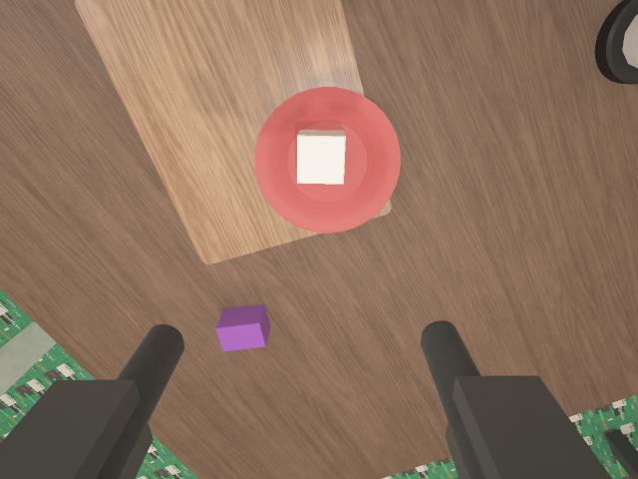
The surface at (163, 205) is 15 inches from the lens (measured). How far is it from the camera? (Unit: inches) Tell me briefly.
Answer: The camera is separated from the surface at (163, 205) by 15 inches.
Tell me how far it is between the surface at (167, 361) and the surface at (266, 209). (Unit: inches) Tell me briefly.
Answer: Measured in 3D, the distance from the surface at (167, 361) to the surface at (266, 209) is 11 inches.
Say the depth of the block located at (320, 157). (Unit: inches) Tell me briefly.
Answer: The distance between the lens and the block located at (320, 157) is 12 inches.
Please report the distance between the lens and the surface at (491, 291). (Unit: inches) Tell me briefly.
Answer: The distance between the lens and the surface at (491, 291) is 16 inches.
